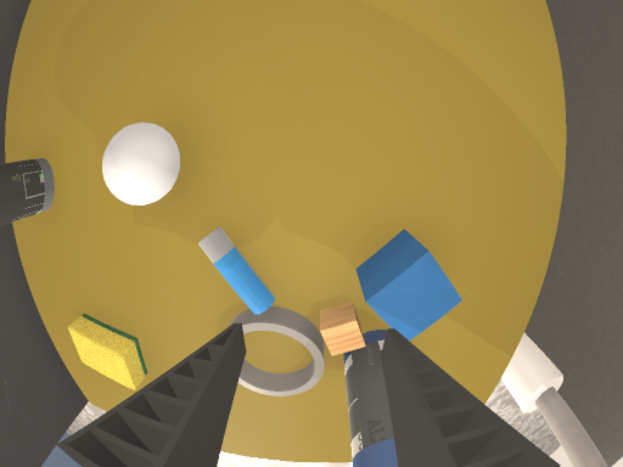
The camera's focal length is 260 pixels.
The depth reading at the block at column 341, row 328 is 17.8 cm.
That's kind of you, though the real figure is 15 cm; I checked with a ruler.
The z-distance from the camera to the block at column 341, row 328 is 15 cm.
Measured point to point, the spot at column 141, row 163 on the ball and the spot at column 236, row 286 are 9 cm apart.
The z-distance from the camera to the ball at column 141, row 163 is 10.5 cm.
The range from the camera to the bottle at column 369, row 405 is 11.7 cm.
